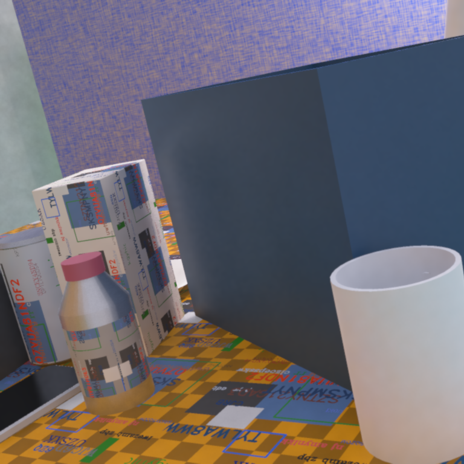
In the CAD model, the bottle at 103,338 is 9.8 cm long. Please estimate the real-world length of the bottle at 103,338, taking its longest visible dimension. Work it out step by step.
Physical span = 9.8 cm (as stated)
No estimate is needed, so the answer is 9.8 cm.
